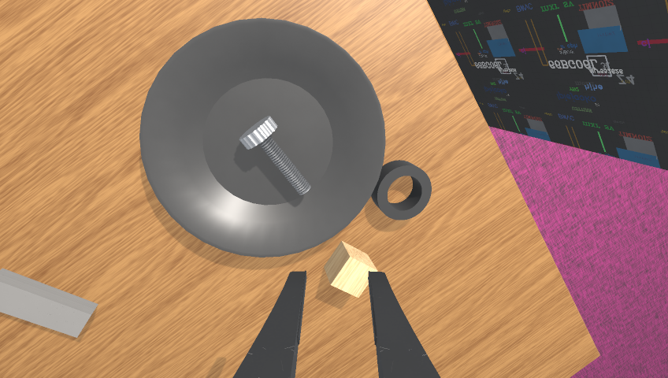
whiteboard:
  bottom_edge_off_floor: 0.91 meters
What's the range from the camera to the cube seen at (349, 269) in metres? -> 0.311 meters.
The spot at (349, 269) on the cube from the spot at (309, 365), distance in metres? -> 0.134 meters.
